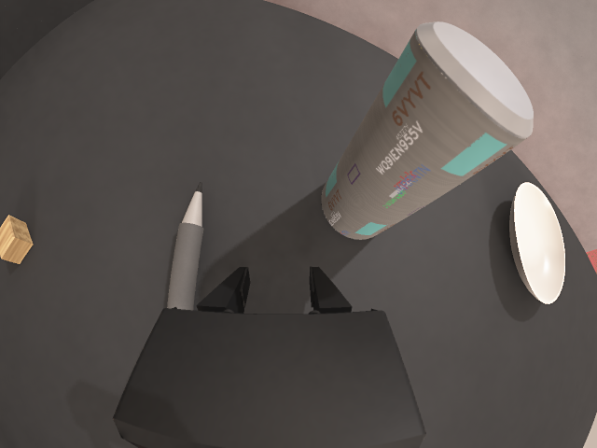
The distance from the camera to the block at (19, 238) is 10.8 centimetres.
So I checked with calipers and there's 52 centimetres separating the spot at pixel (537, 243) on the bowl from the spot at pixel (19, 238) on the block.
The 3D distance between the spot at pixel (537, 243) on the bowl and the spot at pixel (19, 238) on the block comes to 52 centimetres.
